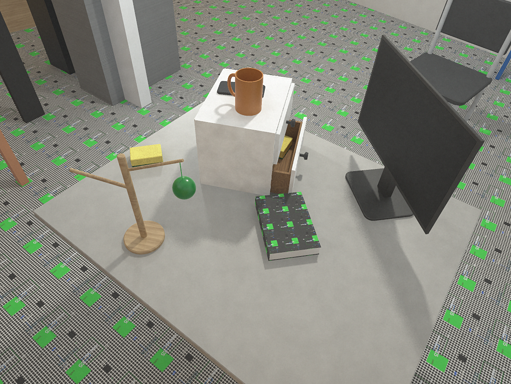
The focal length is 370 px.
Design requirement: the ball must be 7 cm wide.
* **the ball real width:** 5.5 cm.
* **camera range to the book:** 109.7 cm.
